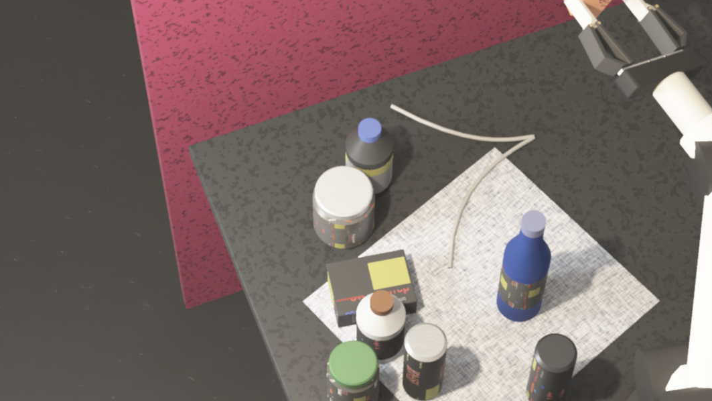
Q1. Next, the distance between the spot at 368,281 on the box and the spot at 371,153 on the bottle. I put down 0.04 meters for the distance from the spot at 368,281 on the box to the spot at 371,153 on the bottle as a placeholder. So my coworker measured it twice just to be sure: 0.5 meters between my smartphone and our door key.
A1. 0.17 meters

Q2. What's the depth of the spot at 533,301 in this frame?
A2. 2.44 meters

